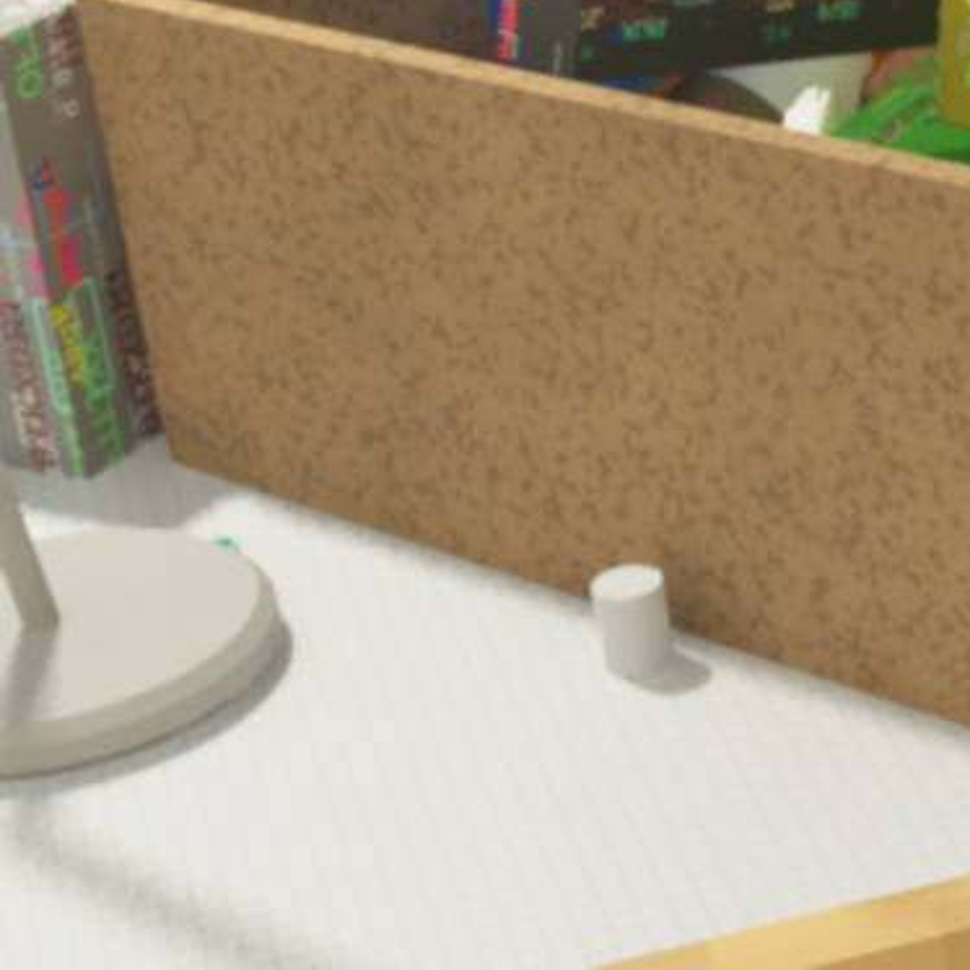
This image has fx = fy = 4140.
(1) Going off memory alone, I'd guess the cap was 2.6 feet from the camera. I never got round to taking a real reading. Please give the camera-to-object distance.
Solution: 4 feet
